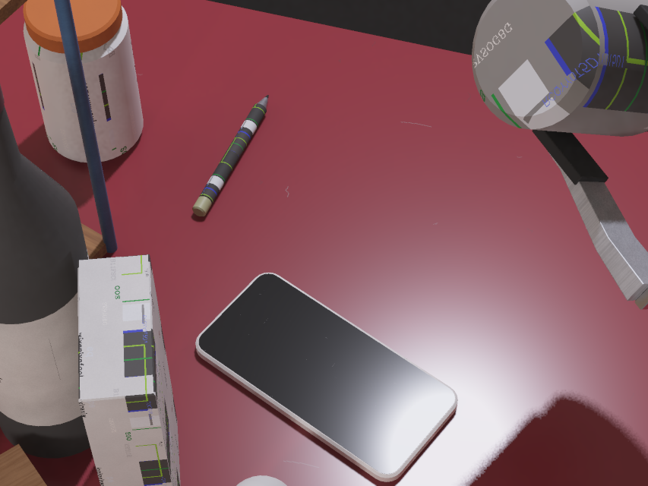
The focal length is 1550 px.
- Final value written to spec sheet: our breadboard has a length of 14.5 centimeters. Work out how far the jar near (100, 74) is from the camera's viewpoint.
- 101.7 centimeters
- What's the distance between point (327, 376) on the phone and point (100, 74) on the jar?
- 24.8 centimeters
